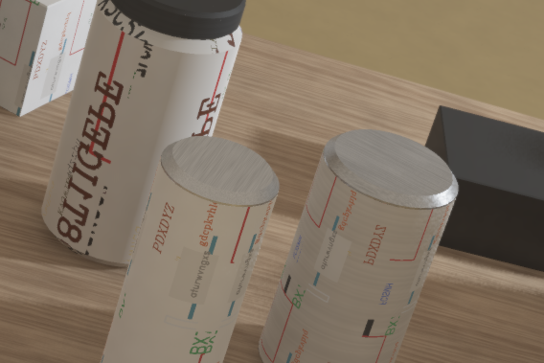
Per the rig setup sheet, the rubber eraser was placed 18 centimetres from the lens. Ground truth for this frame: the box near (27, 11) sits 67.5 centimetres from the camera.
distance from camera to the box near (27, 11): 67.5 centimetres
